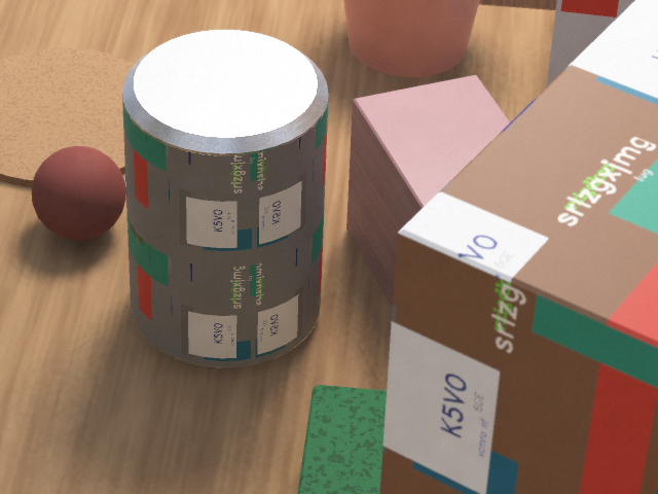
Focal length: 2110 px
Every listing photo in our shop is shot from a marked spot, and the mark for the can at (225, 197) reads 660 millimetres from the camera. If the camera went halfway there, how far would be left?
330 millimetres.
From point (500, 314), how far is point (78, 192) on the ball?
401 millimetres.
